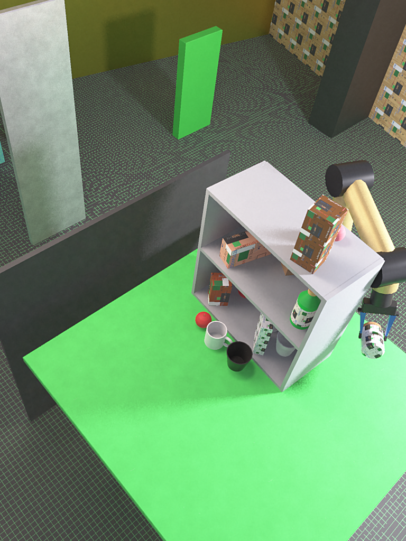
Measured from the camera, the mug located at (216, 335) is 1.93 metres away.
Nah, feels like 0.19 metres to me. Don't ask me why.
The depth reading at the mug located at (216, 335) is 1.93 metres.
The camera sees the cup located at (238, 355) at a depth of 1.88 metres.
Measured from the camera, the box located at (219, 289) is 1.92 metres away.
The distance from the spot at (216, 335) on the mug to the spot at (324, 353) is 0.38 metres.
